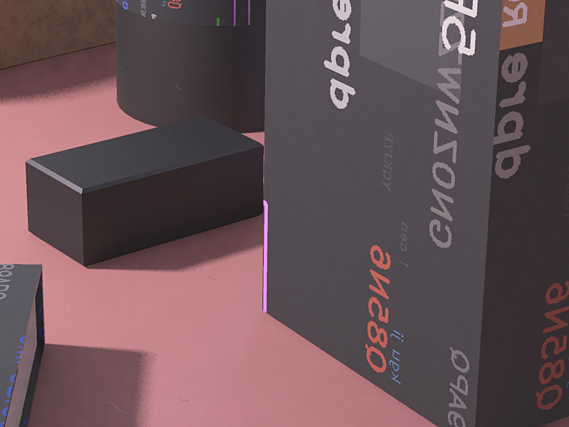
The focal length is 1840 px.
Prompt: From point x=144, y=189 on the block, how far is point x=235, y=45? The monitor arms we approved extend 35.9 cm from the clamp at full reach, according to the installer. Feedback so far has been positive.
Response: 10.5 cm.

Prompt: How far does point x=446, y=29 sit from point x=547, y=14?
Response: 2.4 cm.

